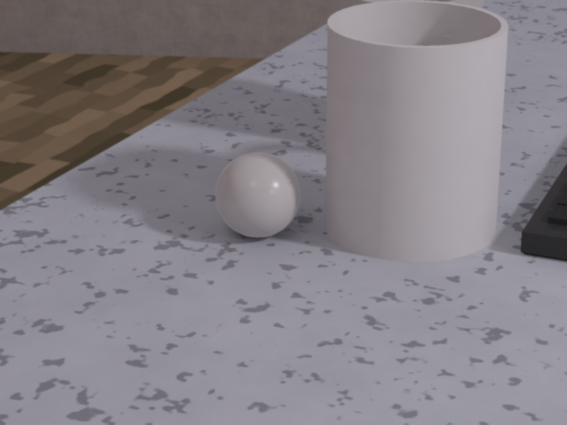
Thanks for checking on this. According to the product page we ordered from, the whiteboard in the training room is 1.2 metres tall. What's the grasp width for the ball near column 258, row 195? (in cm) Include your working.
Depth ≈ 66.7 cm
Edge pixels: (215, 194), (300, 194)
Apparent size = 300 − 215 = 85 px
Focal length ≈ 1450 px
True size = depth × apparent size / focal length = 66.7 × 85 / 1450 = 3.9 cm
